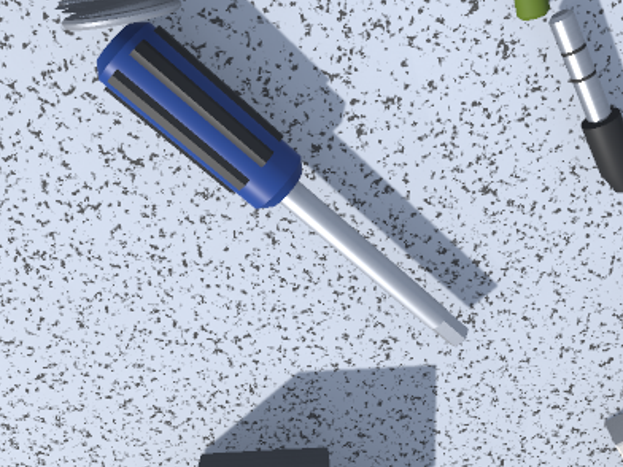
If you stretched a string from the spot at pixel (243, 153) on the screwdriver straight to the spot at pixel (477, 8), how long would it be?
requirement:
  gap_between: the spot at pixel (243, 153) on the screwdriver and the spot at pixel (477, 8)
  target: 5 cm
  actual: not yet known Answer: Roughly 6.9 cm in a straight line.
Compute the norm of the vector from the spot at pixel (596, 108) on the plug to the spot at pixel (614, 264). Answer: I get 5.4 cm.
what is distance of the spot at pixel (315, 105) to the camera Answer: Somewhere near 17.7 cm.
